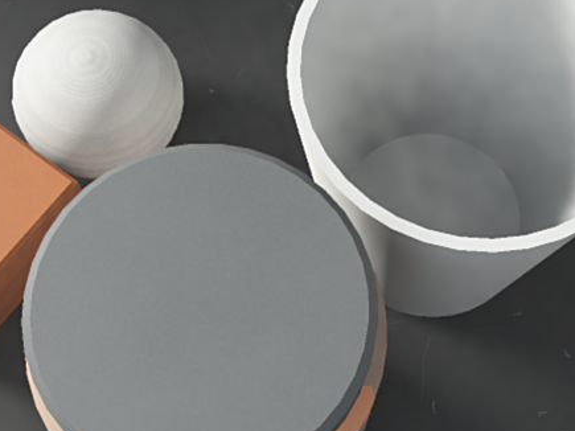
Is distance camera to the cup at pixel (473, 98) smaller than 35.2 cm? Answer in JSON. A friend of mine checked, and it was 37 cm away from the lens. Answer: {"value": false}
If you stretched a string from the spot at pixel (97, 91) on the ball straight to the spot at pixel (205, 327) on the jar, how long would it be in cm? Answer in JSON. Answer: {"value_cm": 13}
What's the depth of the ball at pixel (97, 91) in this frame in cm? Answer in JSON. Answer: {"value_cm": 34.8}
